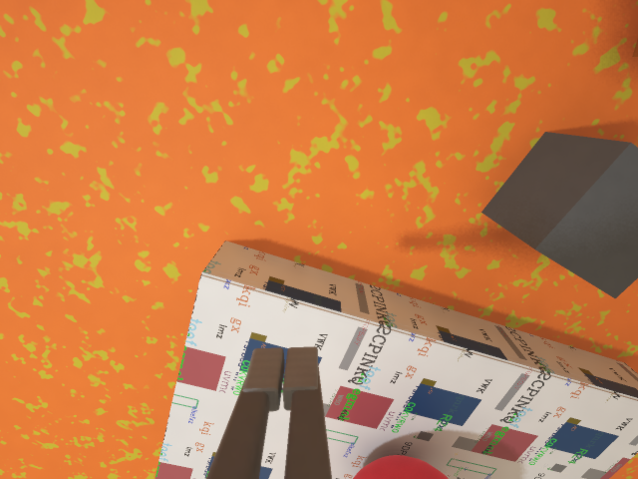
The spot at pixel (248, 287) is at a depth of 13.2 centimetres.
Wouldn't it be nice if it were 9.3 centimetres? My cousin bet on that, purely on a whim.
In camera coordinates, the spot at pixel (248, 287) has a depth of 13.2 centimetres.
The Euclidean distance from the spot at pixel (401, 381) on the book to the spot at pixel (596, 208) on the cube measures 10.6 centimetres.
